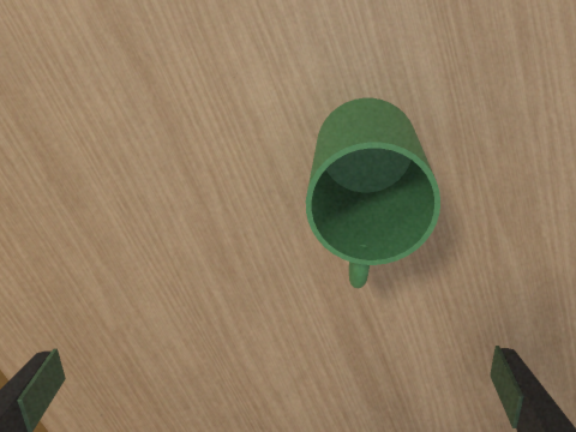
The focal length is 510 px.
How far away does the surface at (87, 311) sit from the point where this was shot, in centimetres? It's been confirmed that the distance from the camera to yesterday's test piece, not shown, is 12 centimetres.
43.6
